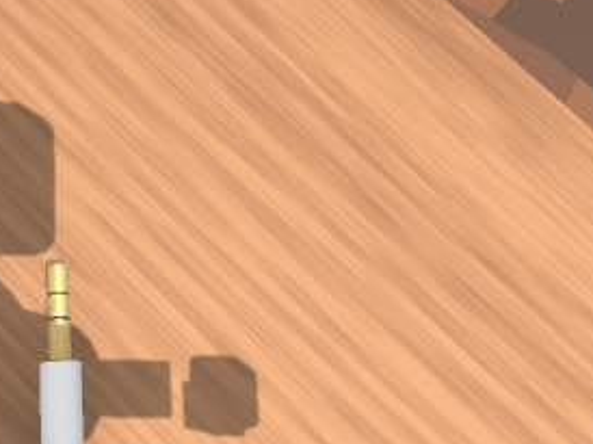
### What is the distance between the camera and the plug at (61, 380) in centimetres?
18.8

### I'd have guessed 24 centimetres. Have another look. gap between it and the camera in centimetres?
18.8

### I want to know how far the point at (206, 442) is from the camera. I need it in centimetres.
20

